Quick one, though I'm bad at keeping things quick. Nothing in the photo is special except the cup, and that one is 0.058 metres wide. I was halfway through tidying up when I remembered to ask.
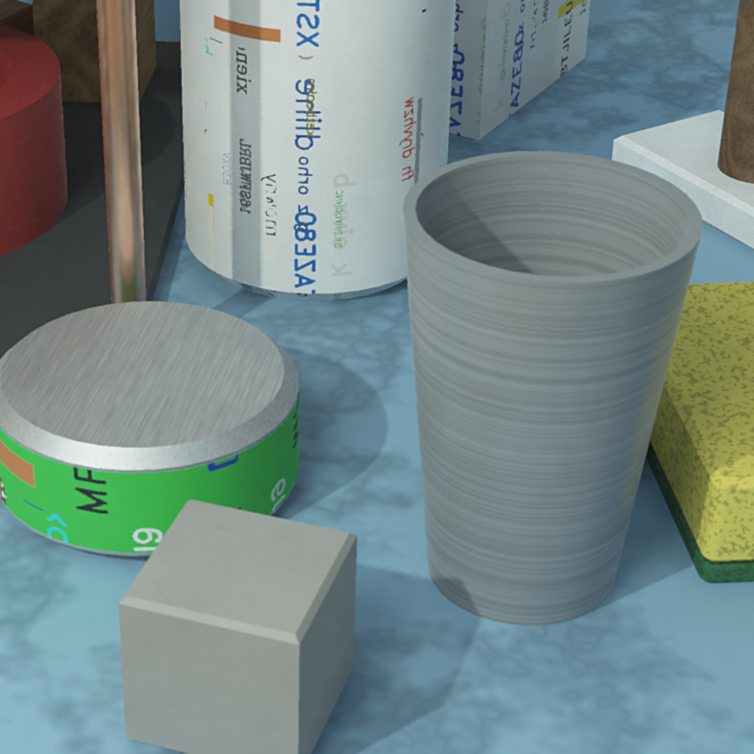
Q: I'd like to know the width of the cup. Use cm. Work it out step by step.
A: Actual span = 5.8 cm (as stated)
So the width is 5.8 cm.
